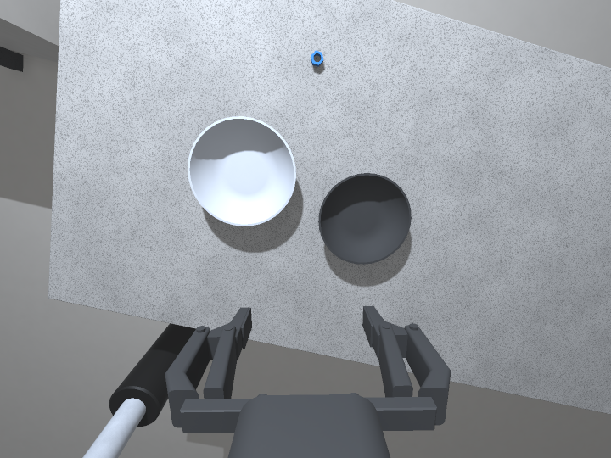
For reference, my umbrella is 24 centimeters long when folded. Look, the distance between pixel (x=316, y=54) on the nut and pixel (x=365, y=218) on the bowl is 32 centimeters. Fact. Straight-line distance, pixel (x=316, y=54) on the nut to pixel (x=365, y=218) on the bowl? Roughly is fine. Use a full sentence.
Pixel (x=316, y=54) on the nut and pixel (x=365, y=218) on the bowl are 32 centimeters apart.
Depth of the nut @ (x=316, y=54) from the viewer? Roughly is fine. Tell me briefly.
The scene depth at the nut @ (x=316, y=54) is 50 centimeters.
